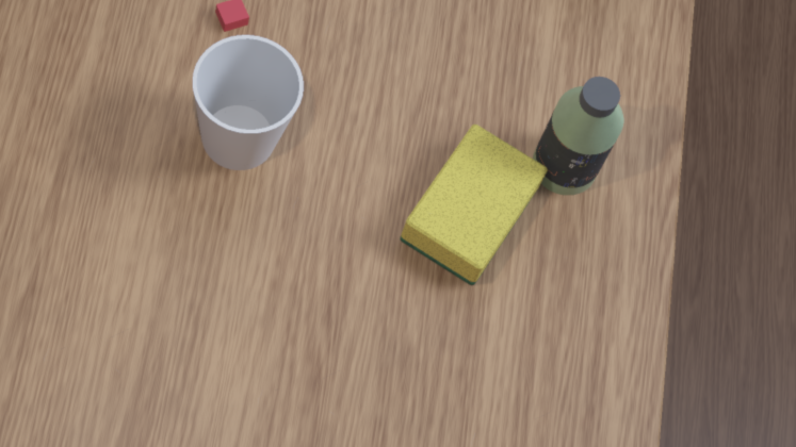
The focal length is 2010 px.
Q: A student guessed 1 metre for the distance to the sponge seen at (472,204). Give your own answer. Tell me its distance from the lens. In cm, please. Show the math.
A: Real size ≈ 7.2 cm
Edges: (435, 179), (510, 228)
Apparent size = √((510 - 435)² + (228 - 179)²) = 90 px
Distance = focal length · real size / apparent size = 2010 · 7.2 / 90 = 160.8 cm
